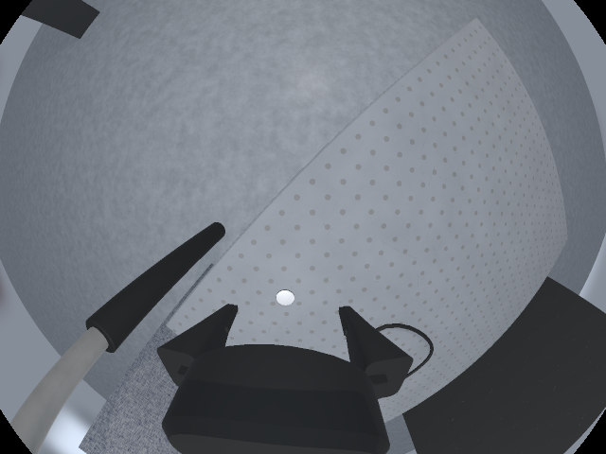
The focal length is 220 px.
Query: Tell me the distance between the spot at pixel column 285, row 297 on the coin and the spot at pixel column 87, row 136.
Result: About 171cm apart.
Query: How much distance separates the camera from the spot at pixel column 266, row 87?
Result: Estimated at 89cm.
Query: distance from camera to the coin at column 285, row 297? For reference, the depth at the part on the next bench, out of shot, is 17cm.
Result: Looks like 26cm.
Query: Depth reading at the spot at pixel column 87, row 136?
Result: Around 88cm.
